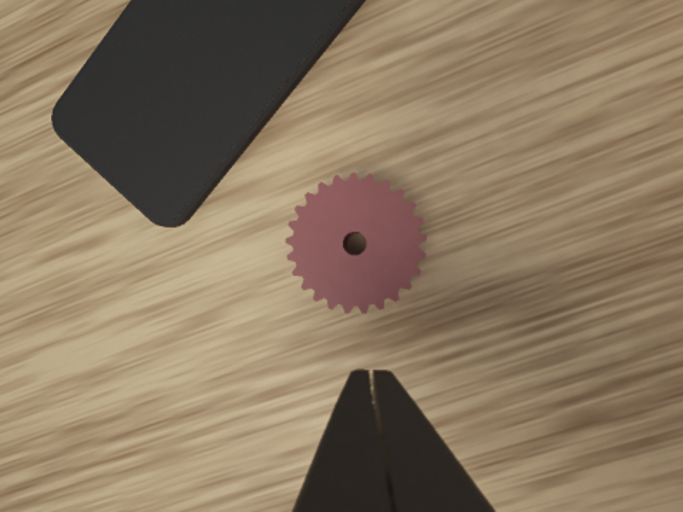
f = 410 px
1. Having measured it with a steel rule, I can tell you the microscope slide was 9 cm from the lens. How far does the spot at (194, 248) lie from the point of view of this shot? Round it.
17 cm
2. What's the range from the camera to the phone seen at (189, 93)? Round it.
16 cm
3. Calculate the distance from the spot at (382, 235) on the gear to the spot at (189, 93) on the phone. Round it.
10 cm
